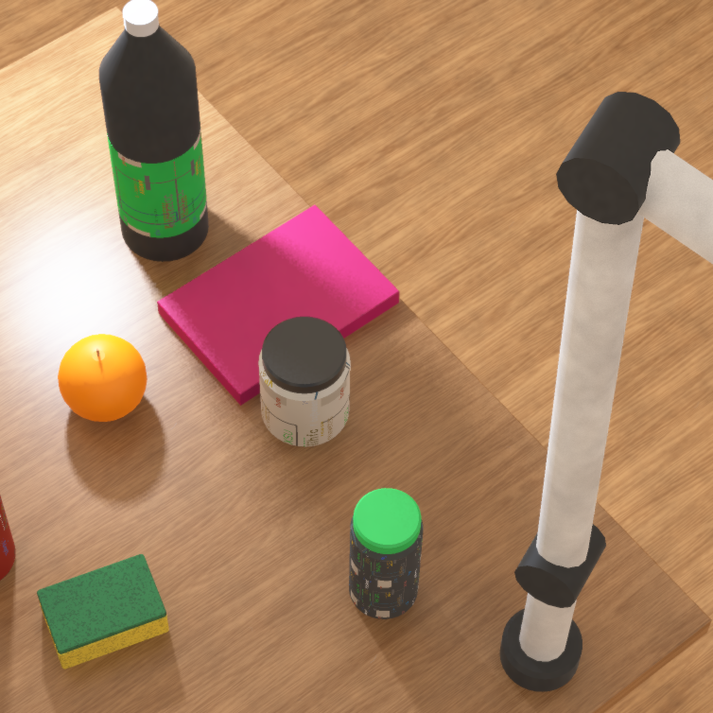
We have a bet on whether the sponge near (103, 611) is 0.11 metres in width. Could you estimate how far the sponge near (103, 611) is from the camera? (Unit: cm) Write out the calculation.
Actual size ≈ 9.9 cm
Edges: (49, 630), (158, 591)
Size in the image = √((158 - 49)² + (630 - 591)²) = 116 px
Focal length ≈ 1960 px
Depth = focal length · actual size / size in the image = 1960 · 9.9 / 116 = 167.3 cm
